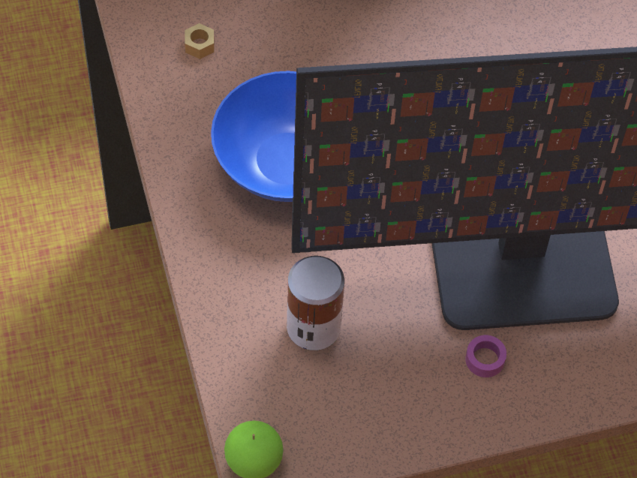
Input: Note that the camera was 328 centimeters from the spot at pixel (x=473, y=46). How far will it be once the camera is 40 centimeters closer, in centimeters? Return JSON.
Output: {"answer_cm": 288}
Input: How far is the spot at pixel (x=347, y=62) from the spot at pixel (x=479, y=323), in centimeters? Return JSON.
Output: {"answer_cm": 58}
